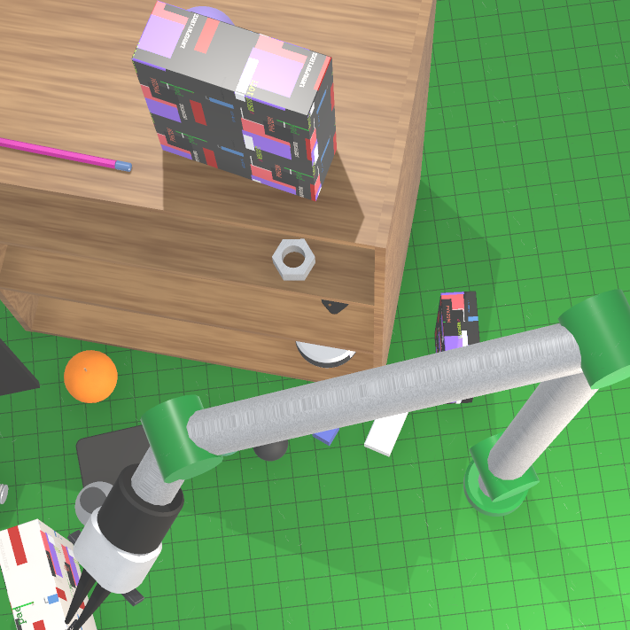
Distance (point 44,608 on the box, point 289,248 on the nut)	1.6 ft.
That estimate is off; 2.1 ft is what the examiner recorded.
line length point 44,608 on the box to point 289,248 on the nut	2.1 ft.
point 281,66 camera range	5.2 ft.
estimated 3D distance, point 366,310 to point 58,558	2 ft.
